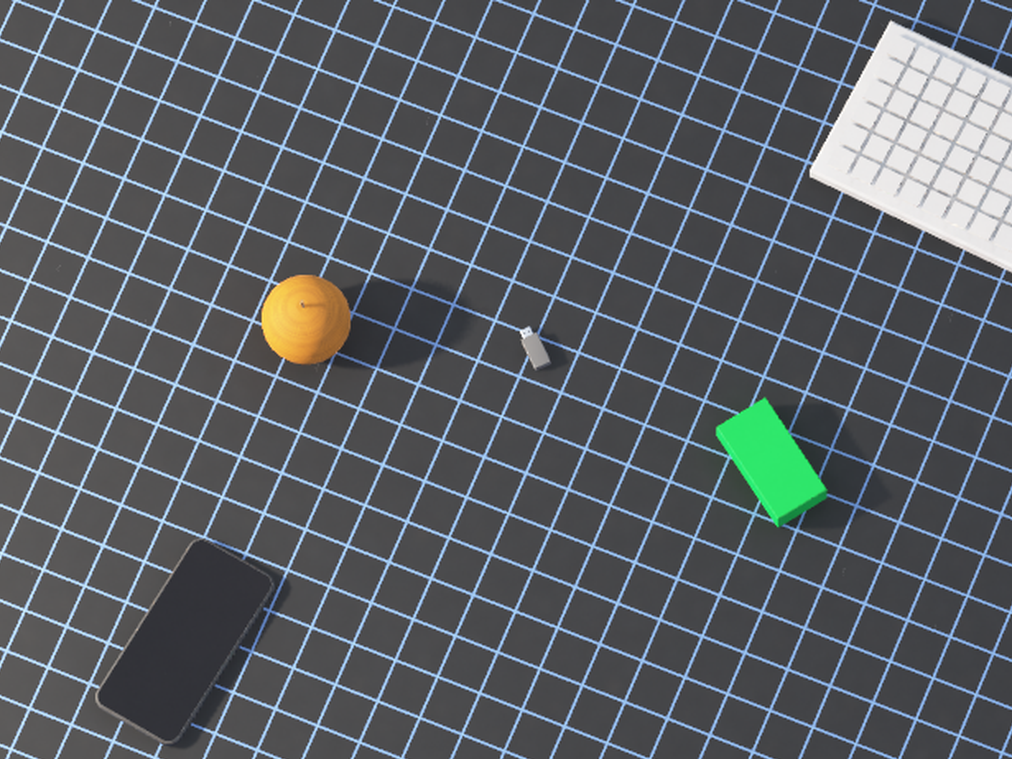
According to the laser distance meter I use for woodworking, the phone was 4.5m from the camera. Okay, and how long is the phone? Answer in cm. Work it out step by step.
Distance ≈ 450.0 cm (from the question)
Edges: (132, 726), (238, 557)
Apparent span = √((238 − 132)² + (726 − 557)²) = 199 px
Focal length ≈ 6290 px
Actual span = distance × apparent span ÷ focal length = 450.0 × 199 ÷ 6290 = 14.2 cm
